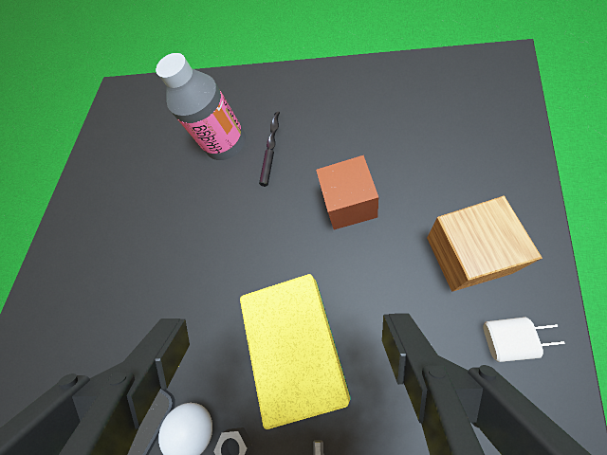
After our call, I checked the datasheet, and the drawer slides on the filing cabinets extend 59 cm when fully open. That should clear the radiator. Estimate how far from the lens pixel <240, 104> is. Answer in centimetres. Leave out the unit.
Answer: 41.6
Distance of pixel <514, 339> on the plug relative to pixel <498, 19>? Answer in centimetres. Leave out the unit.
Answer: 136.4
